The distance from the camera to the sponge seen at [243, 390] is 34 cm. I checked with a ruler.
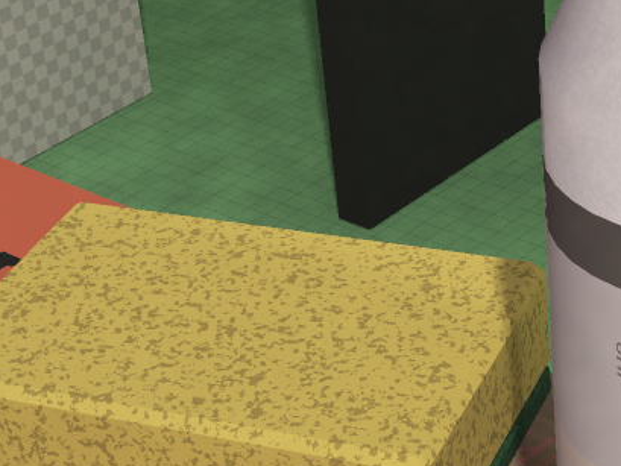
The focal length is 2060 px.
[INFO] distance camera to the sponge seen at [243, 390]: 34 cm
